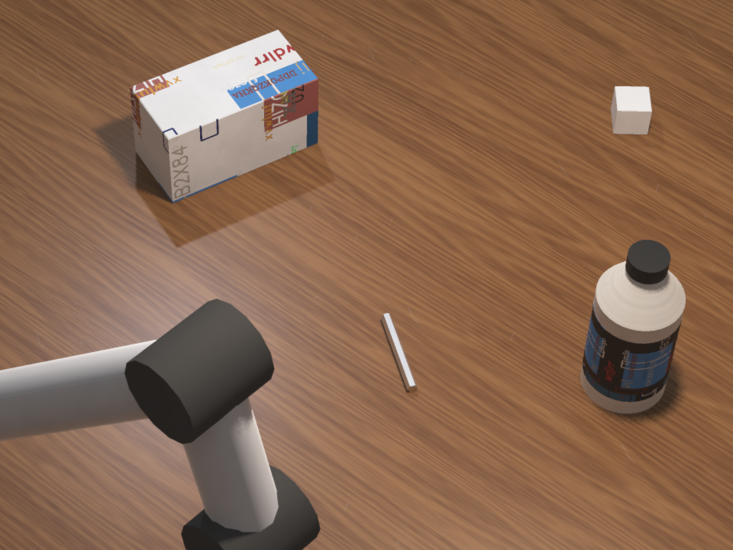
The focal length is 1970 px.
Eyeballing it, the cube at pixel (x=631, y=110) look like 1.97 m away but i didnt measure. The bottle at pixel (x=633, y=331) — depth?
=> 1.38 m
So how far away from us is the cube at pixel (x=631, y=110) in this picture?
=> 1.62 m
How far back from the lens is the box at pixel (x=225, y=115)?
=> 1.53 m
